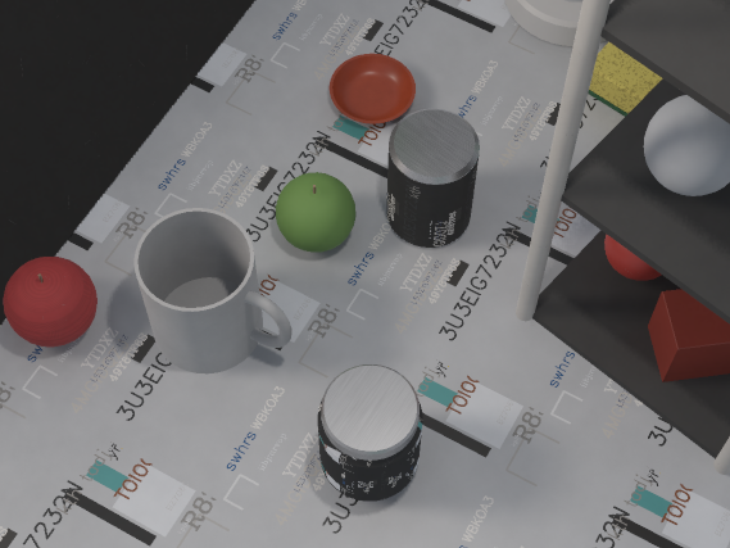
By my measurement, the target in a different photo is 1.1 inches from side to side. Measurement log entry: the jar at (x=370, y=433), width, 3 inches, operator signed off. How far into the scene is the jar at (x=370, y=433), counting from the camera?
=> 39.9 inches
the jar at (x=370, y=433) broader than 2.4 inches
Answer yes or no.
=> yes
